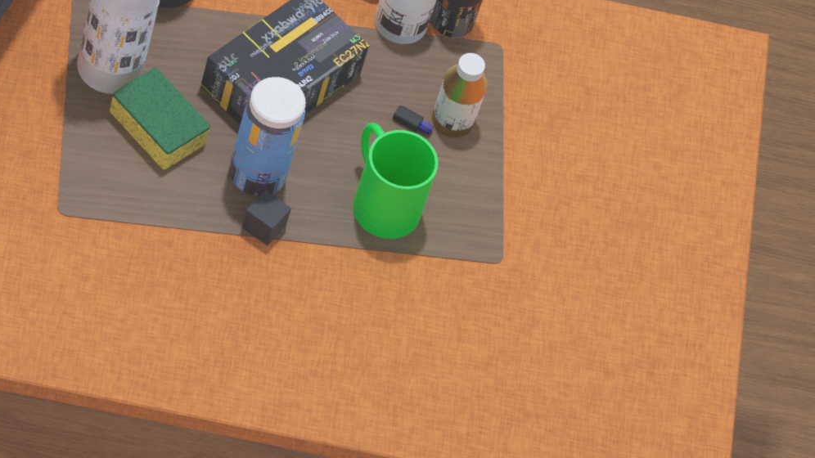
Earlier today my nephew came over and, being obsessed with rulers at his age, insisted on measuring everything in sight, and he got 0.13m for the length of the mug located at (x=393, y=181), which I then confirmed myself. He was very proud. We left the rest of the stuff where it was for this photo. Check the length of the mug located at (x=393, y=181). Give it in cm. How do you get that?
Real span = 13.0 cm, as given
There's nothing to calculate: the length is 13.0 cm.
